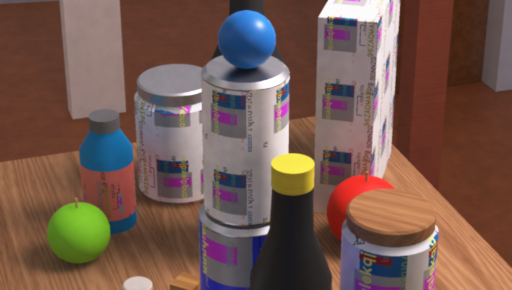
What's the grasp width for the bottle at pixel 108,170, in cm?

About 5.2 cm.

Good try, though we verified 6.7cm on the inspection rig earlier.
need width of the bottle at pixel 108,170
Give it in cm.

6.7 cm.

